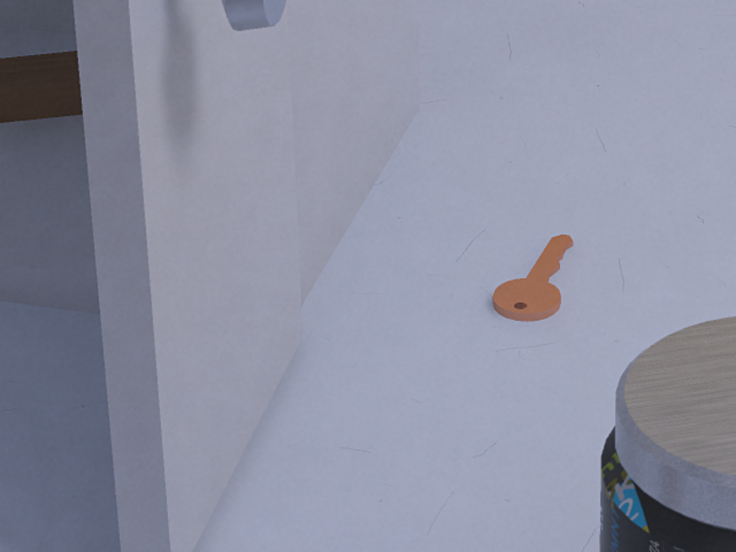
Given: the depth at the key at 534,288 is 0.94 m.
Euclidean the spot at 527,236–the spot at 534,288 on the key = 0.037 m
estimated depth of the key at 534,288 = 0.94 m
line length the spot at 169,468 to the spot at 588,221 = 0.23 m
